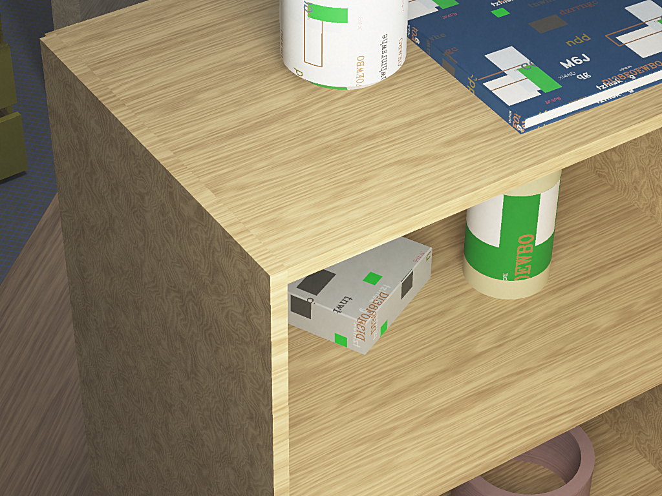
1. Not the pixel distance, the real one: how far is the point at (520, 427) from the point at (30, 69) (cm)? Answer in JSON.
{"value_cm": 235}
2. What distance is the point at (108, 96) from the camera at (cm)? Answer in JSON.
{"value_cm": 87}
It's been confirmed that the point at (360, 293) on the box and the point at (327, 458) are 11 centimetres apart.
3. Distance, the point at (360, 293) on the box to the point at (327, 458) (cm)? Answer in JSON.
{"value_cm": 11}
